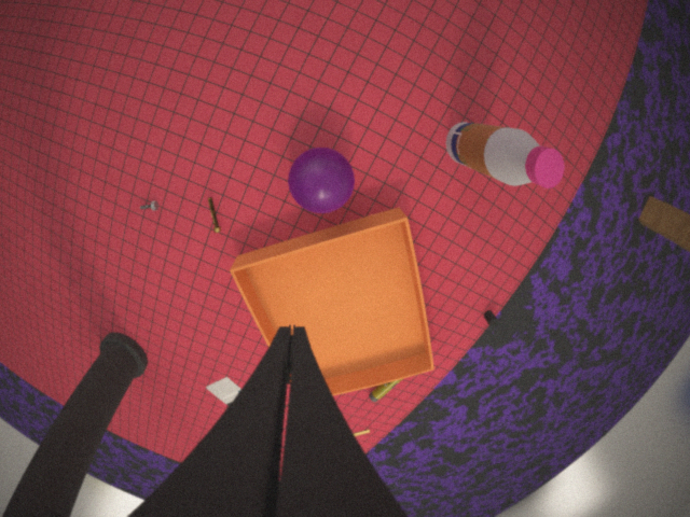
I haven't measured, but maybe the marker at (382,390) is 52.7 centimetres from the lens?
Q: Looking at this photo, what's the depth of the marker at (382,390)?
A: 47.7 centimetres
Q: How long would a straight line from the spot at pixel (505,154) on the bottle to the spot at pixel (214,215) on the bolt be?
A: 30.7 centimetres
